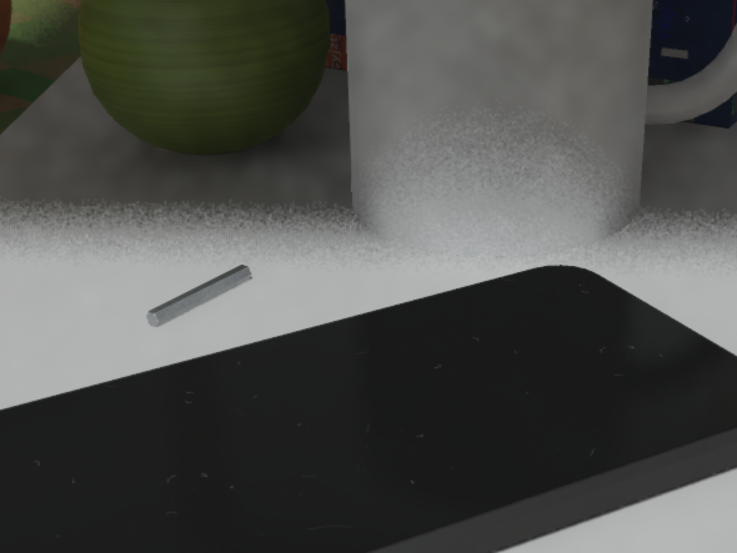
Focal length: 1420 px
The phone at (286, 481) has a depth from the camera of 0.24 m.
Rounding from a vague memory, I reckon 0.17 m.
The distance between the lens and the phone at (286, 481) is 0.24 m.
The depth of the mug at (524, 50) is 0.32 m.
